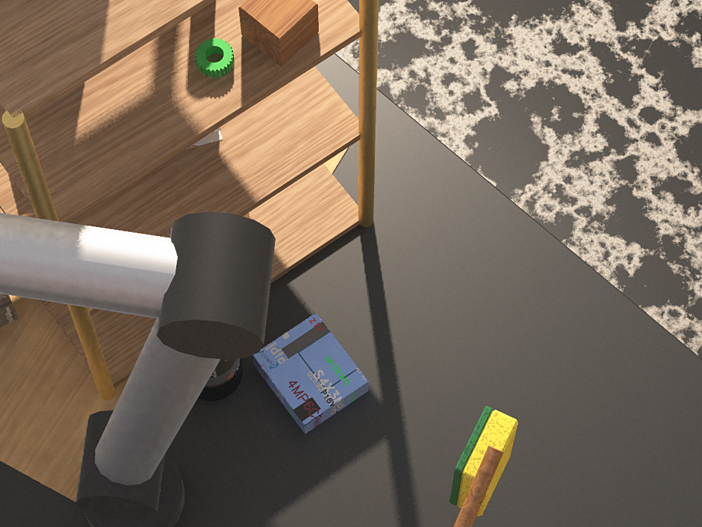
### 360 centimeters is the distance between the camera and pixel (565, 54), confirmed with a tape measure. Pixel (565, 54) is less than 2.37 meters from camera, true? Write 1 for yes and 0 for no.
0

